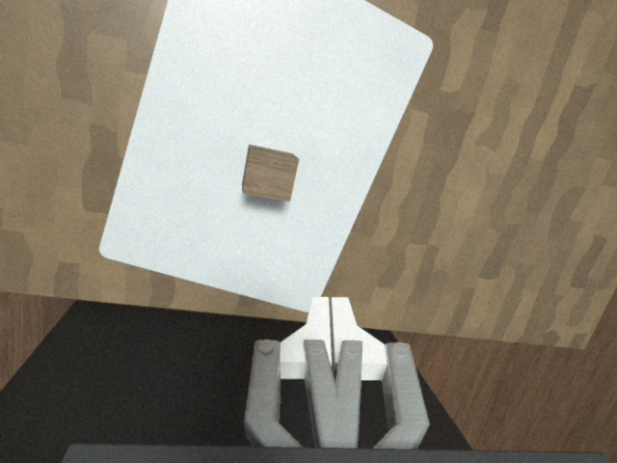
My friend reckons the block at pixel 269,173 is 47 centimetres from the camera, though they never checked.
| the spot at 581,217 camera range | 49 centimetres |
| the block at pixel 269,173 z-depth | 34 centimetres |
